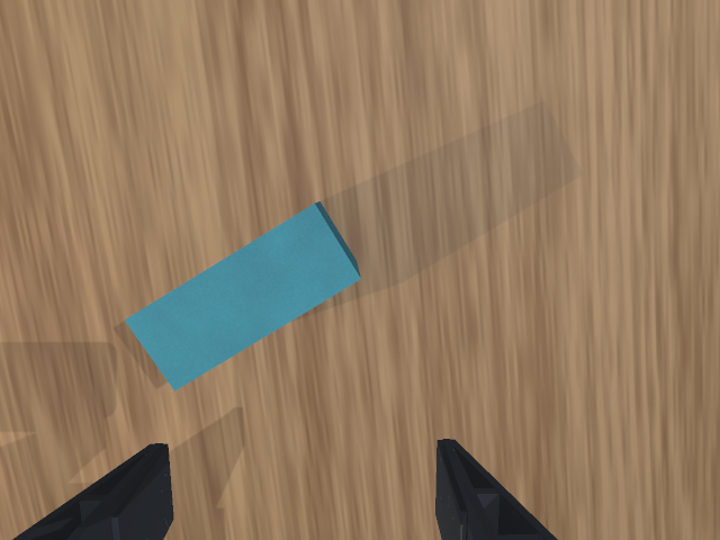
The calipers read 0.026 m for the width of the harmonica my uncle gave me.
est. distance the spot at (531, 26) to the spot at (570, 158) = 0.07 m
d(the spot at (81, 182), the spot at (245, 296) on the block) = 0.12 m
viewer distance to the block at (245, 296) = 0.22 m
